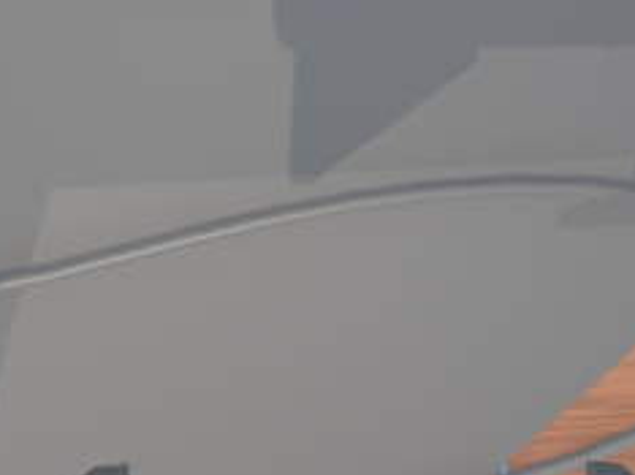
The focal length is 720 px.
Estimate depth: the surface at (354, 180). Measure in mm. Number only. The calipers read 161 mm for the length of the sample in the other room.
190
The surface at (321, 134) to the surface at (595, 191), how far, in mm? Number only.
74
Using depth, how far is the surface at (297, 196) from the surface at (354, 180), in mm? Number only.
16
